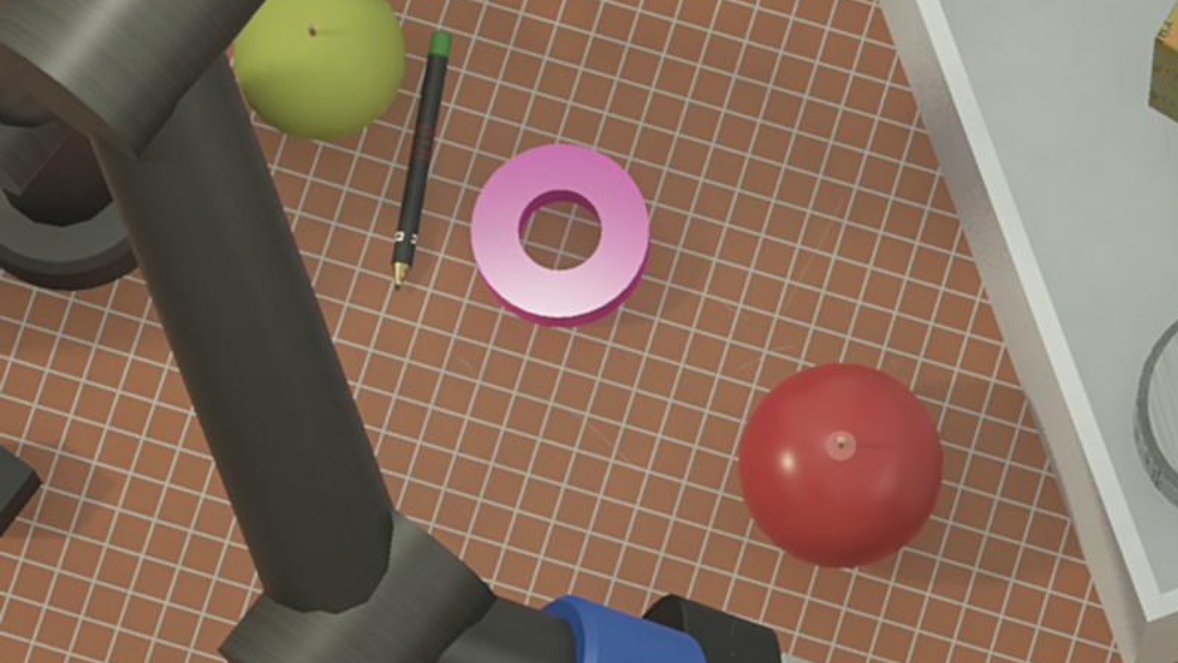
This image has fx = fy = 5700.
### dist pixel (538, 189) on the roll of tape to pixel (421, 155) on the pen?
About 0.05 m

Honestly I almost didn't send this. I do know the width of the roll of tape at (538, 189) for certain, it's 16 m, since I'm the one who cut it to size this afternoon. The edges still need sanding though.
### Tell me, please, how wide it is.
That 16 m doesn't fit this picture. I'd estimate 0.07 m.

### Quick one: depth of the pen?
About 2.18 m

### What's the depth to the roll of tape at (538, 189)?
About 2.17 m

